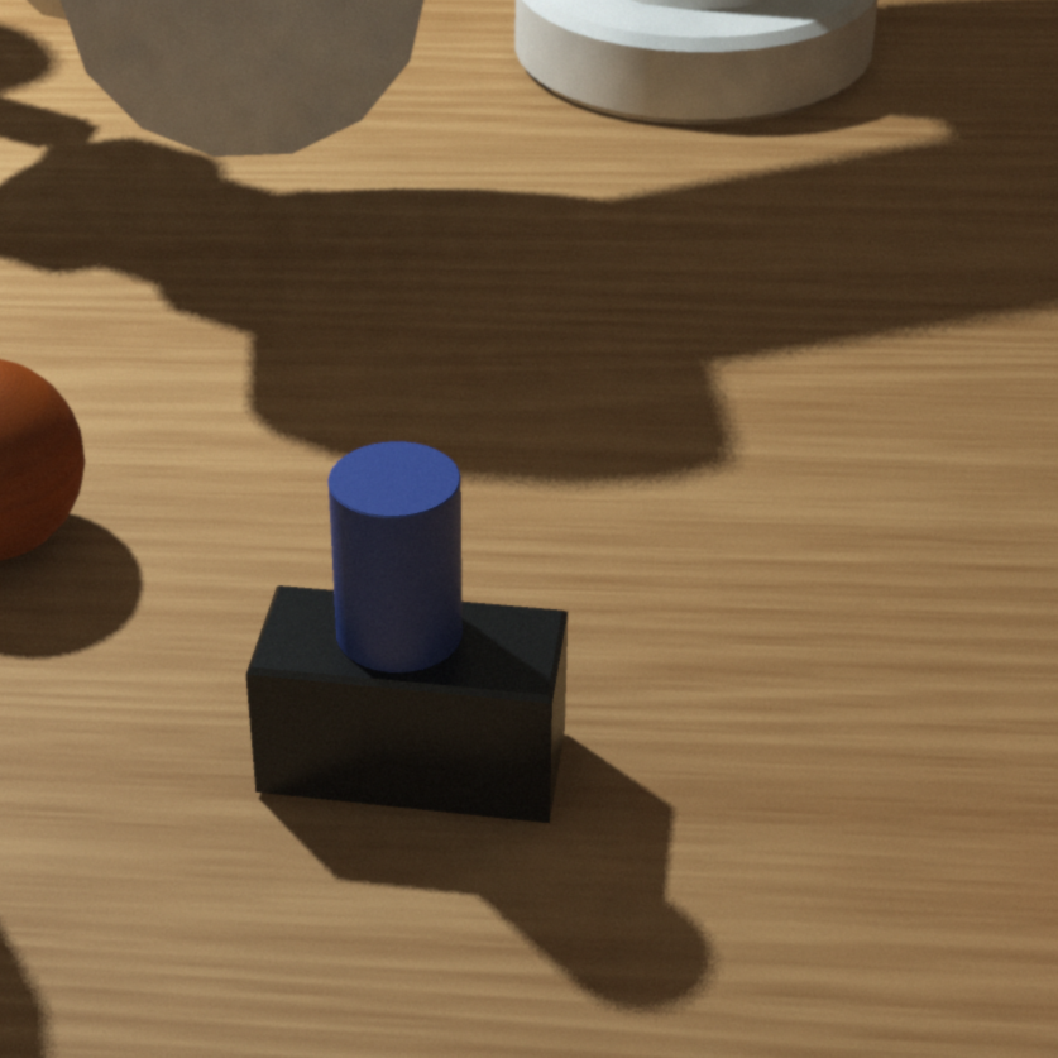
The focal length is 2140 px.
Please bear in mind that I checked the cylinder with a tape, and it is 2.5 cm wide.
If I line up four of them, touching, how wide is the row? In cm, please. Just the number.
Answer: 10
